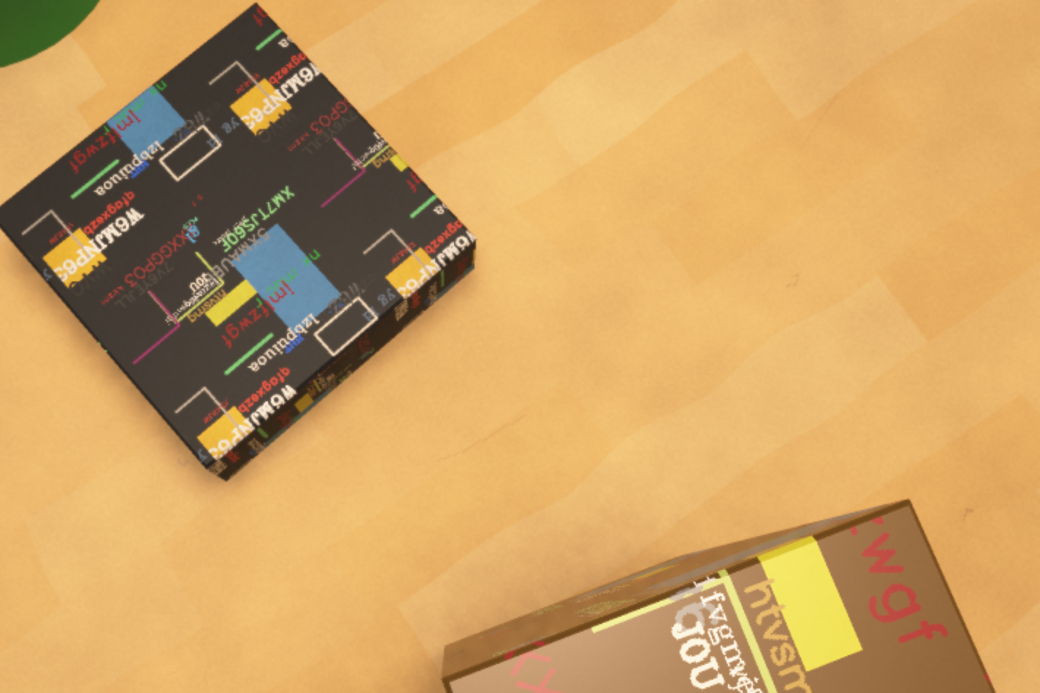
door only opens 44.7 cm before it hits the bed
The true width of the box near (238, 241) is 8.5 cm.
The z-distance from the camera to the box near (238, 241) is 29.8 cm.
